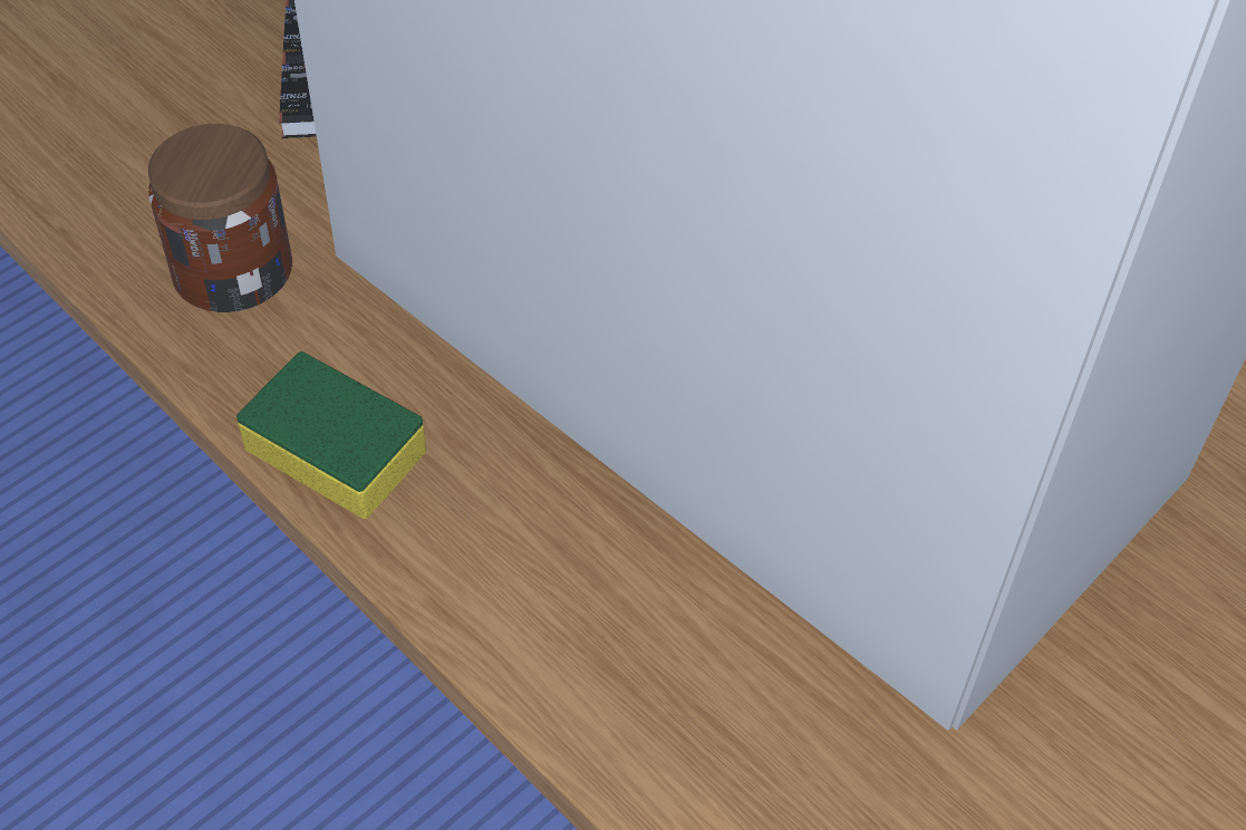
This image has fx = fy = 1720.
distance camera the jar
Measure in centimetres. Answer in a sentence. Seen from the camera, the jar lies at a depth of 107.1 centimeters.
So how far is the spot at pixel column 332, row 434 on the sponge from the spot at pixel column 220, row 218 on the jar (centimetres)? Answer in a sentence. Between the spot at pixel column 332, row 434 on the sponge and the spot at pixel column 220, row 218 on the jar, the distance is 15.9 centimeters.
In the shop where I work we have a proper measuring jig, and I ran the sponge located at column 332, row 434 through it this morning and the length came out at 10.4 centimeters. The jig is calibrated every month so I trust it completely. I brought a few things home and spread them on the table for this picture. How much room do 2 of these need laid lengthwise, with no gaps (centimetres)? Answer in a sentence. That would be 20.8 centimeters.
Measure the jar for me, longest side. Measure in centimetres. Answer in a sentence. The overall length of the jar works out to 12.1 centimeters.
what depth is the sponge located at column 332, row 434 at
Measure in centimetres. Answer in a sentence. Seen from the camera, the sponge located at column 332, row 434 lies at a depth of 103.3 centimeters.
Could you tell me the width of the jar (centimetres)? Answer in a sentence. The width of the jar is 7.8 centimeters.
